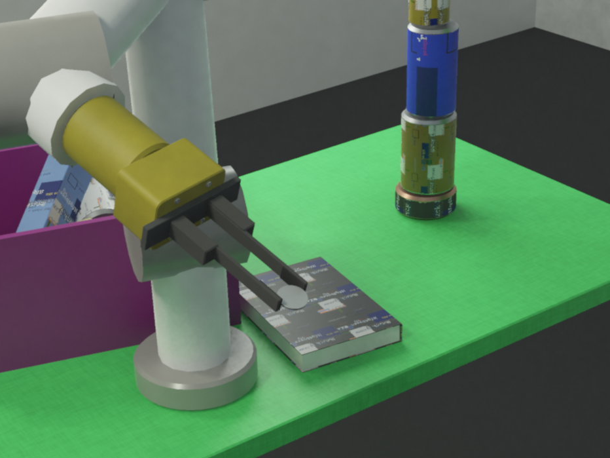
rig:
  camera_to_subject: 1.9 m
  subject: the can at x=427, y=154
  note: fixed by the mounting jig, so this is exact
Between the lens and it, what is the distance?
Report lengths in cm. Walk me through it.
Distance from the camera ≈ 190.0 cm (from the question)
No estimate is needed, so the answer is 190.0 cm.
